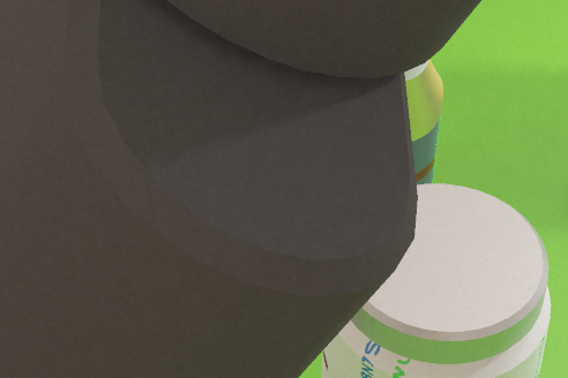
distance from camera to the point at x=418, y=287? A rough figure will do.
58 centimeters
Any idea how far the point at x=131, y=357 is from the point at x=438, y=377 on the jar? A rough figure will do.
33 centimeters
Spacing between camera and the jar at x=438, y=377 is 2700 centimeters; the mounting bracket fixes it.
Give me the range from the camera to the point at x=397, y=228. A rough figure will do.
26 centimeters
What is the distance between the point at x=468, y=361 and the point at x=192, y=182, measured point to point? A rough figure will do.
34 centimeters
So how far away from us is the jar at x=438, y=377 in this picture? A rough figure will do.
2700 centimeters can't be right. It looks like about 58 centimeters.
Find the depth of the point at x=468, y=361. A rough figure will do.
57 centimeters
